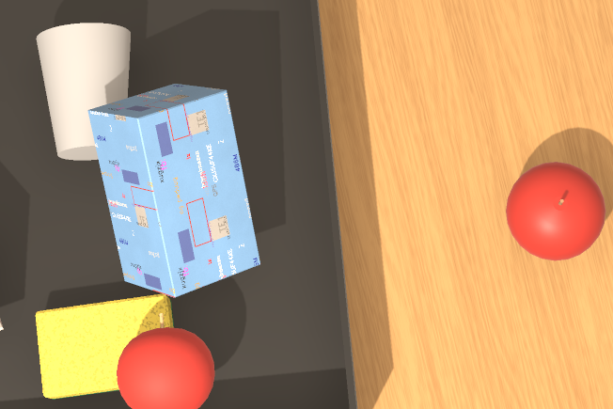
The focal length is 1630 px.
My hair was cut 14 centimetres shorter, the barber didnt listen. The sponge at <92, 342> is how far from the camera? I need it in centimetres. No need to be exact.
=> 116
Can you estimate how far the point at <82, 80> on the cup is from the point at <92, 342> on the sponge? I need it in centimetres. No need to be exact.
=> 19
